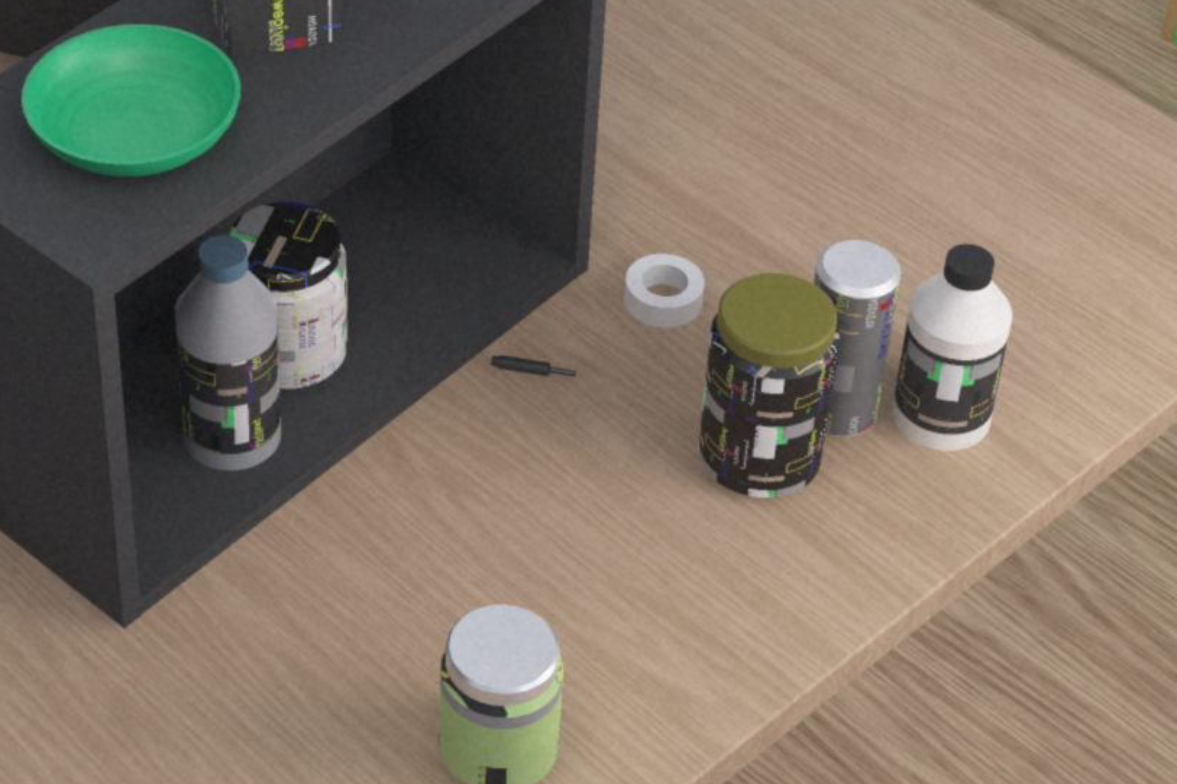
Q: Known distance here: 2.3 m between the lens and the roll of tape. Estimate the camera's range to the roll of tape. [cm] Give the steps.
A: Distance = 230.0 cm, as given
So the depth is 230.0 cm.
